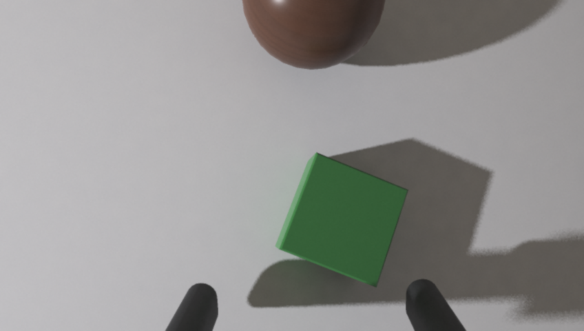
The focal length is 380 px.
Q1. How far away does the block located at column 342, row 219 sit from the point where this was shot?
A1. About 14.4 centimetres

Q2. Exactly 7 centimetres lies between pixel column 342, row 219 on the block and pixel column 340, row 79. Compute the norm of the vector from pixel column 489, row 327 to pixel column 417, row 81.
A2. About 11.8 centimetres

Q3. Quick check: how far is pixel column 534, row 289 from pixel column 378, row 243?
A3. About 8.8 centimetres

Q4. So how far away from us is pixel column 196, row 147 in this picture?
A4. About 16.9 centimetres

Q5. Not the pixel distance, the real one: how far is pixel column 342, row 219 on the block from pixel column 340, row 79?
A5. 7 centimetres

